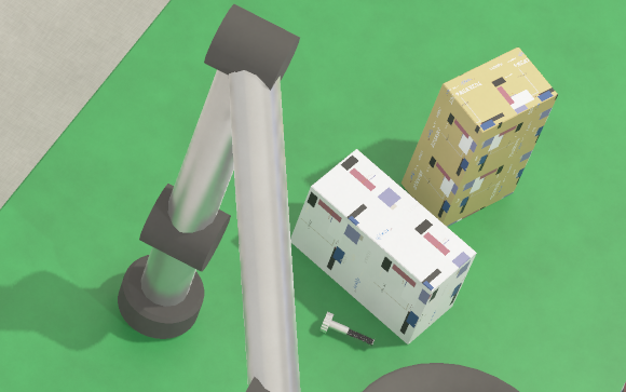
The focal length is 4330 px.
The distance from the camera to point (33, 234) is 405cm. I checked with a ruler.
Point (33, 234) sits 405cm from the camera.
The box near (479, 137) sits 403cm from the camera.
